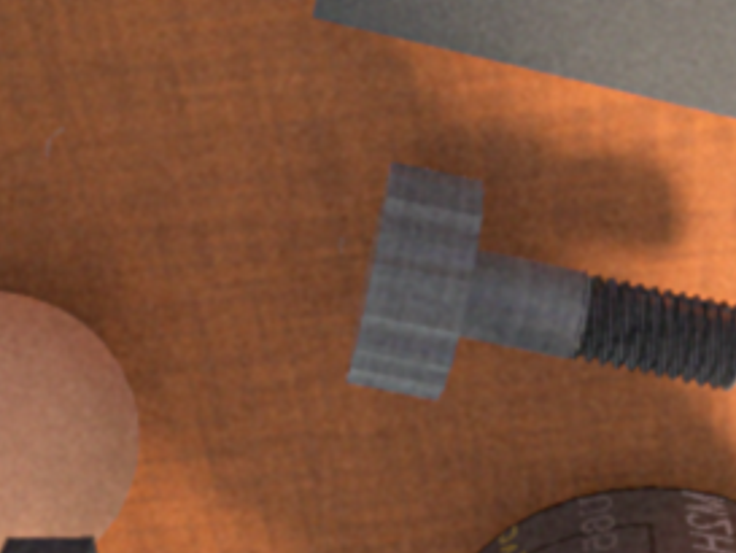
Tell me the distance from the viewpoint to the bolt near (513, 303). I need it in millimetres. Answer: ~166 mm
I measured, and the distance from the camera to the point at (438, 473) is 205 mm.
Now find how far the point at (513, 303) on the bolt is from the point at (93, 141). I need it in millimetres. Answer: ~60 mm
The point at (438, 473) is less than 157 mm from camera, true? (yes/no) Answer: no
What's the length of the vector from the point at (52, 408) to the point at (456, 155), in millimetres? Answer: ~61 mm
